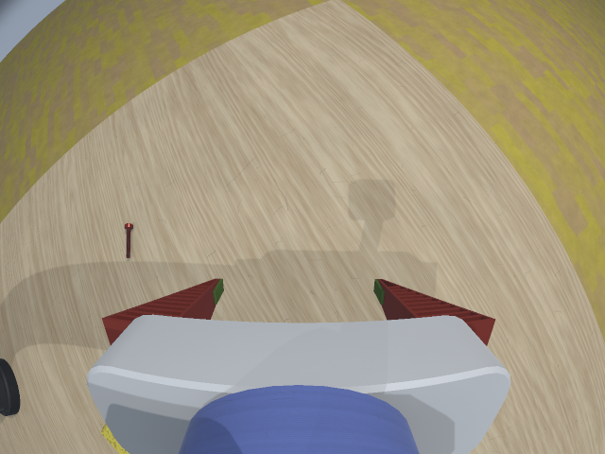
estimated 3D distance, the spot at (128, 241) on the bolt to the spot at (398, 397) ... 284 mm
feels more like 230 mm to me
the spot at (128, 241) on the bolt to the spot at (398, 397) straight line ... 284 mm
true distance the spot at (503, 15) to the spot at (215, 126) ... 1864 mm
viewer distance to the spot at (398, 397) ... 62 mm
